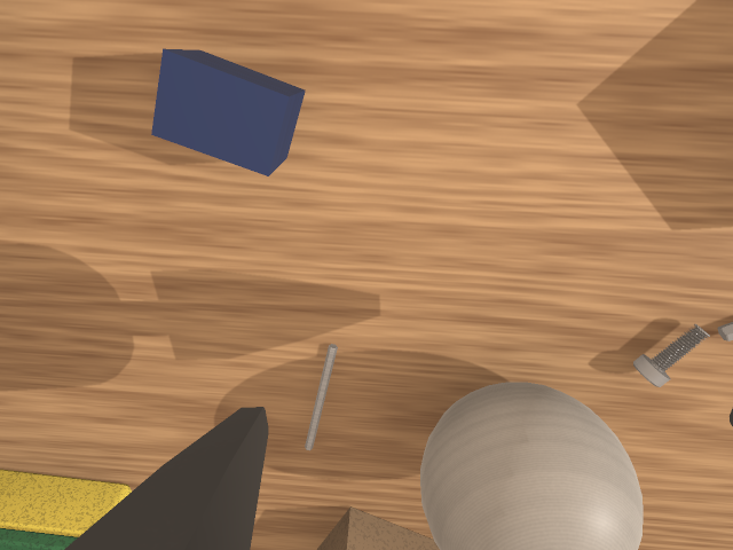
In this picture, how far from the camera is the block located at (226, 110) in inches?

4.3

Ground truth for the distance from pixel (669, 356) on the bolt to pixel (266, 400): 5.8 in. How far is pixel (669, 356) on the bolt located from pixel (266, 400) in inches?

5.8

